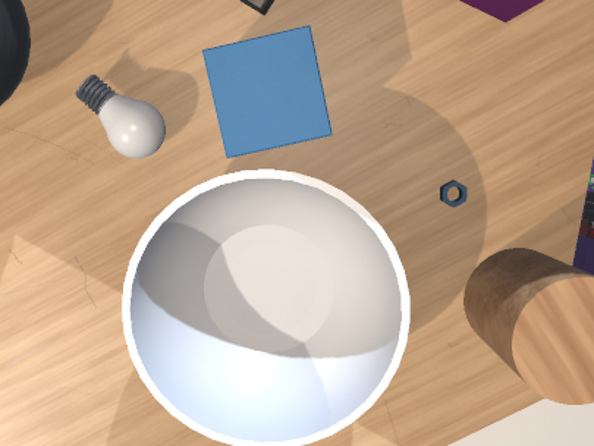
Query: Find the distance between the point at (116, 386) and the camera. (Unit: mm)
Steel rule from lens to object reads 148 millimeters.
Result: 148 millimeters.
